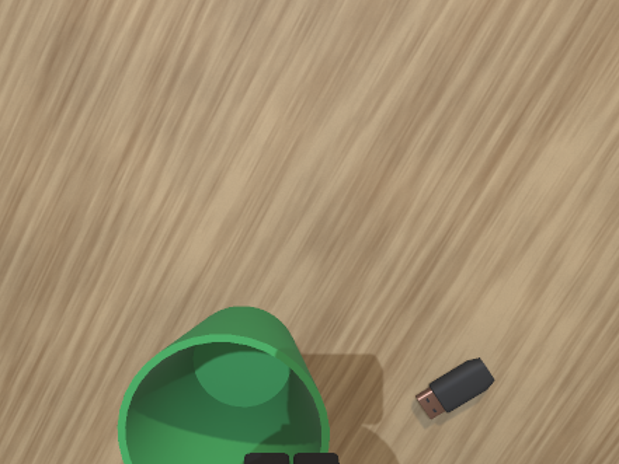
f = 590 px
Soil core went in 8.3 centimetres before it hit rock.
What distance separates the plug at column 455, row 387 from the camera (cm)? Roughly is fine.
approx. 29 centimetres
